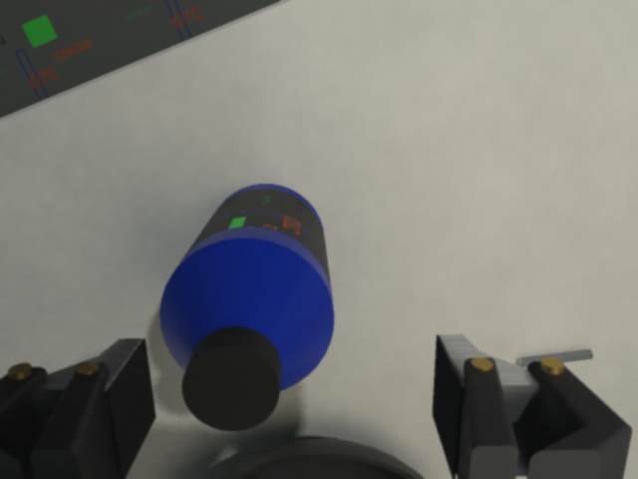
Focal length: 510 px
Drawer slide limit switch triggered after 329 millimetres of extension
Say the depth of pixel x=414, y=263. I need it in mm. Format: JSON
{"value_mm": 312}
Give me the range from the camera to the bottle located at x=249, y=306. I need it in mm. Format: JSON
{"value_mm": 173}
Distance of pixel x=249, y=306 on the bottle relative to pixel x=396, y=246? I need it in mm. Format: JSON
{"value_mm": 153}
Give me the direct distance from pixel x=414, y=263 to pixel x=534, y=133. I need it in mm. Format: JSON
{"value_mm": 102}
